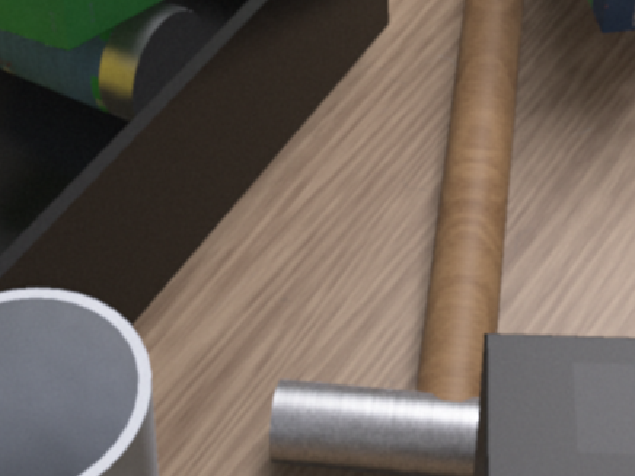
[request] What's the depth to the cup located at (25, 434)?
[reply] roughly 39.4 cm
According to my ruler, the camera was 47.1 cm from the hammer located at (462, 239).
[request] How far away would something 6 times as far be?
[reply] 282.6 cm
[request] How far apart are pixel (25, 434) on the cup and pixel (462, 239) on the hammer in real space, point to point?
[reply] roughly 16.2 cm
